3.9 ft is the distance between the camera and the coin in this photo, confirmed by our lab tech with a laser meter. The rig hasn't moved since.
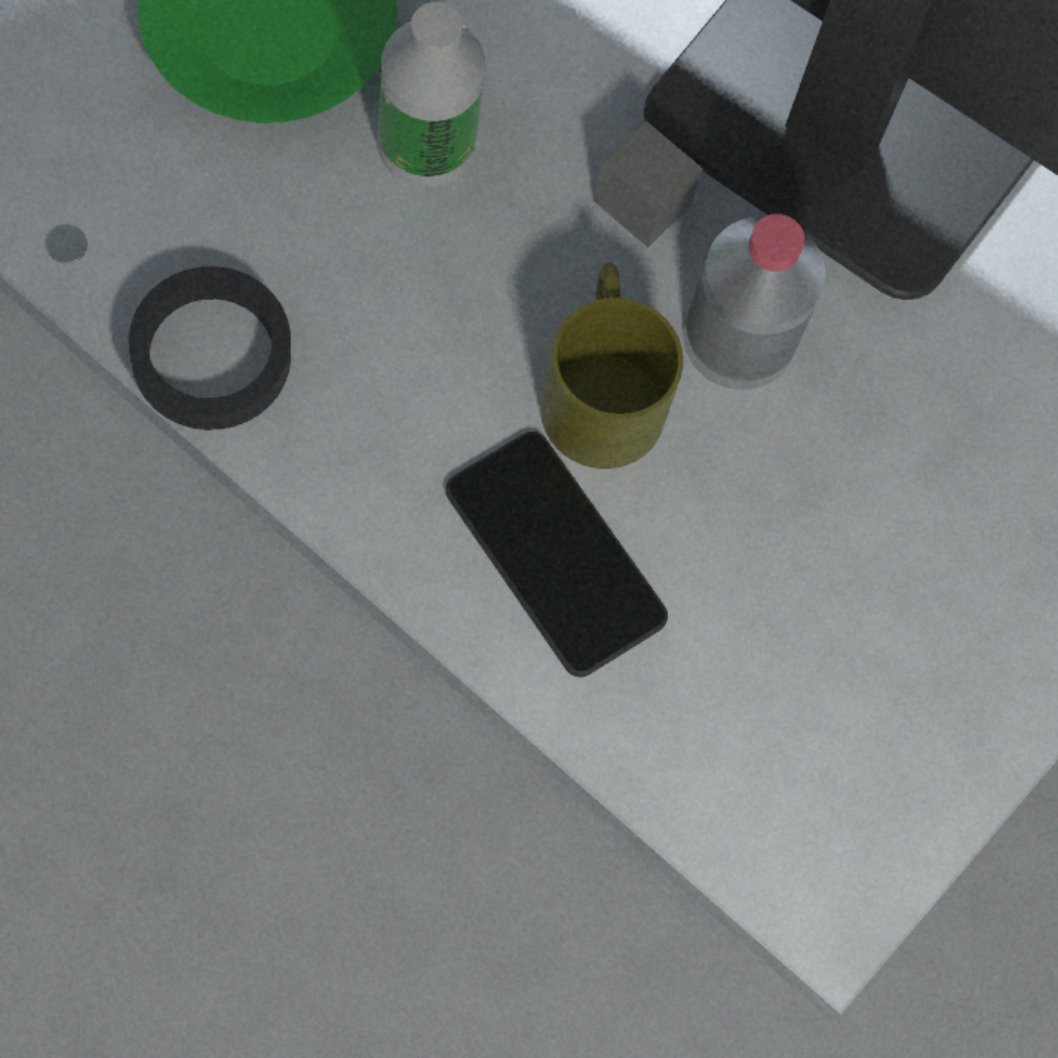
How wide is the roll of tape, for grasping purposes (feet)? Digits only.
0.2
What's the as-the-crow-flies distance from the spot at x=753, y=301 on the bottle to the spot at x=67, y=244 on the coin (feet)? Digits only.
1
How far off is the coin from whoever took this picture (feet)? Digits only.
3.9
